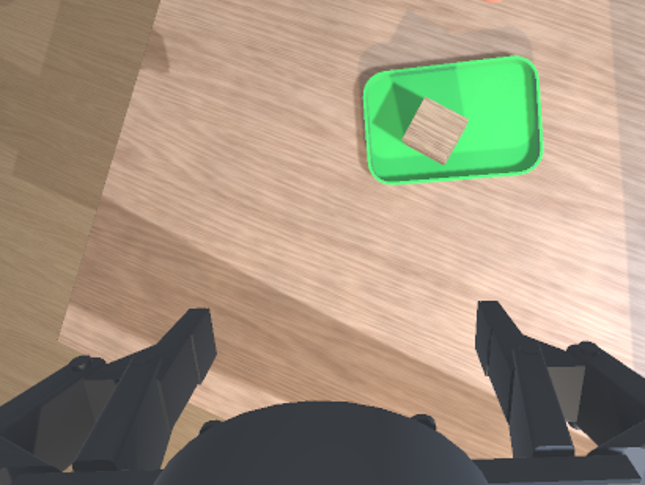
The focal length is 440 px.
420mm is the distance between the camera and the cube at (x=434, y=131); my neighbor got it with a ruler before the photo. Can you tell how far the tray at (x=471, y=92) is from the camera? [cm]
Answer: 45
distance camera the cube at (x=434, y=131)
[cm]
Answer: 42
